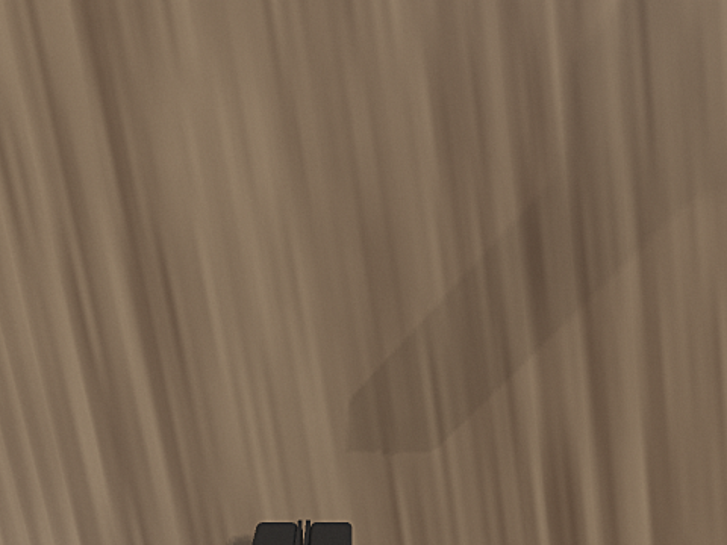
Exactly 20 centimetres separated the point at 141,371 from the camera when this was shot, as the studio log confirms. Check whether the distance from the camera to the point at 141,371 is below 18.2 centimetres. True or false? False
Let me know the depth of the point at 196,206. 19.2 centimetres
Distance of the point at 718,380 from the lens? 20.2 centimetres
